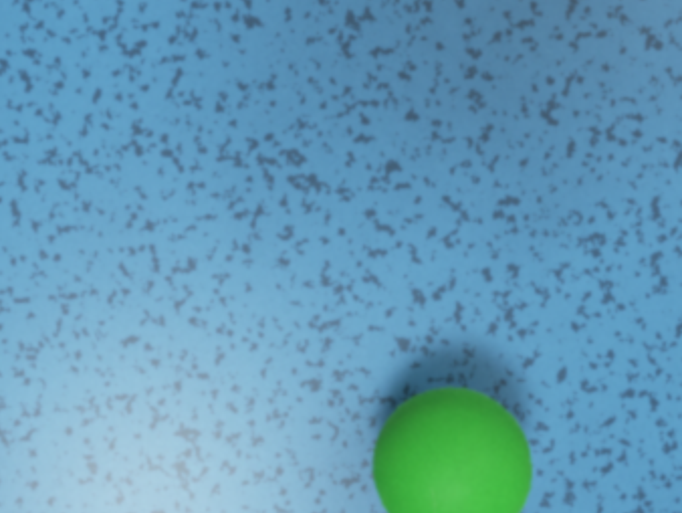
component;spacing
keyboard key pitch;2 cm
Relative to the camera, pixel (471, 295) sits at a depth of 28.6 cm.
